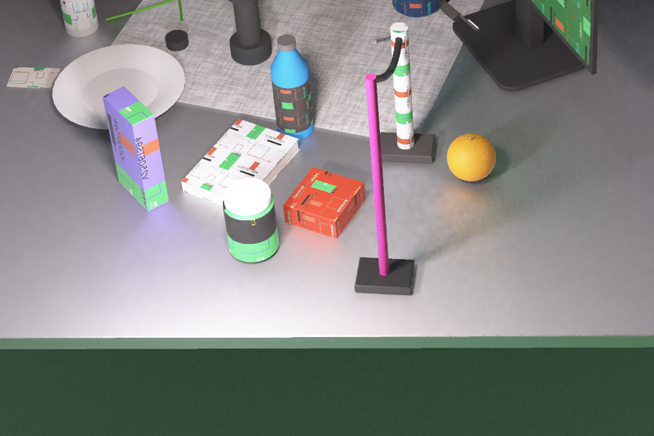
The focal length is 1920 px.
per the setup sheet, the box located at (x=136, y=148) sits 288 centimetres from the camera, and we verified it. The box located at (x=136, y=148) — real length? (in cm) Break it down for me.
Depth ~ 288.0 cm (as stated)
Endpoints: (124, 87), (148, 211)
Size in pixels = sqrt((148 - 124)**2 + (211 - 87)**2) = 126 px
Actual size = depth * size in pixels / focal length = 288.0 * 126 / 1920 = 18.9 cm
